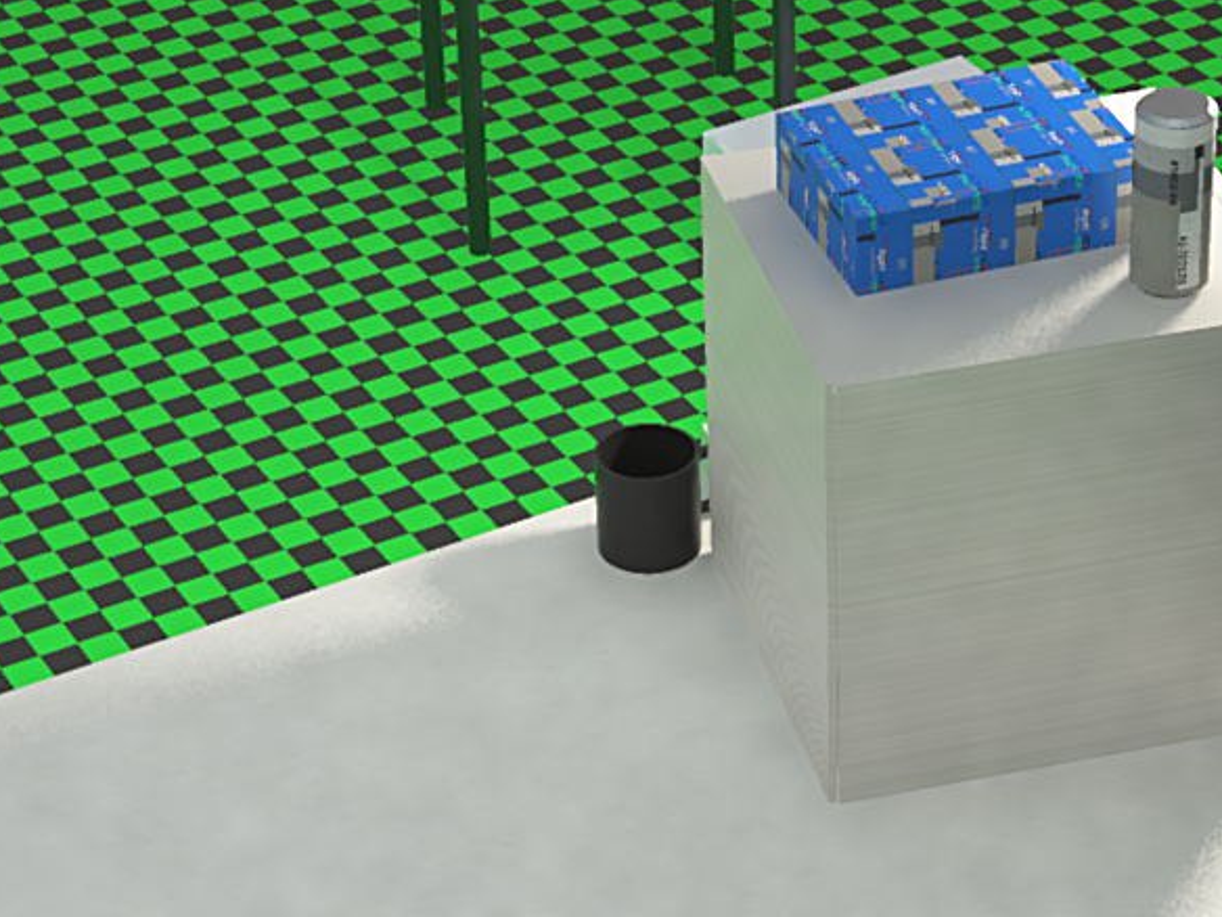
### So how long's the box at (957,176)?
0.23 meters

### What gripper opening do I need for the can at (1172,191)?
0.05 meters

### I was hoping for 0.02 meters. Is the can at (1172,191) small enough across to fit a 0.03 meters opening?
no

